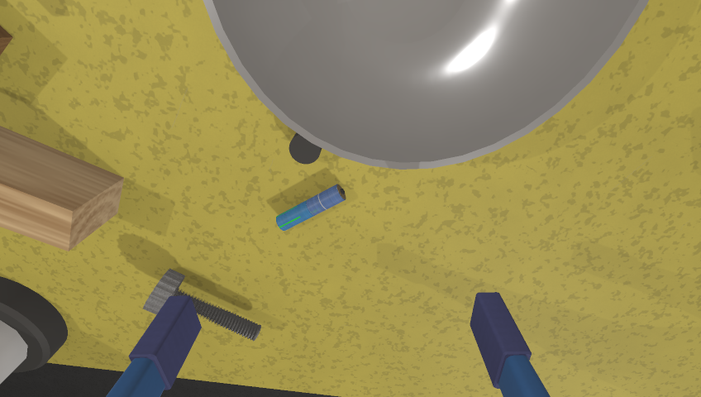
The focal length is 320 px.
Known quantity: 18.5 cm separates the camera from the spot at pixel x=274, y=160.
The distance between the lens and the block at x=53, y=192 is 16.3 cm.
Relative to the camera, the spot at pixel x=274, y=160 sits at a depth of 18.5 cm.
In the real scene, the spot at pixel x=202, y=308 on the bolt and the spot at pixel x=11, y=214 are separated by 11.2 cm, point to point.
